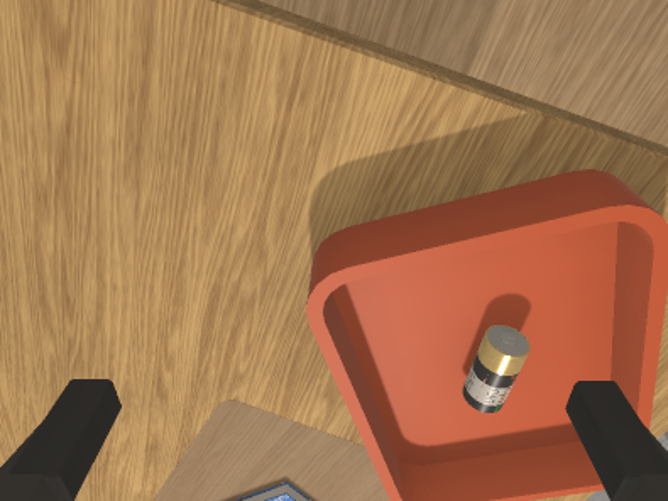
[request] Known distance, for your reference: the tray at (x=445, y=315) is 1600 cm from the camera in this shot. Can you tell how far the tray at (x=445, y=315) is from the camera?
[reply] I think there's been a mix-up: it looks like 27 cm, not 1600 cm.
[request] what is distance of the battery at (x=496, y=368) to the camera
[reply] ~26 cm
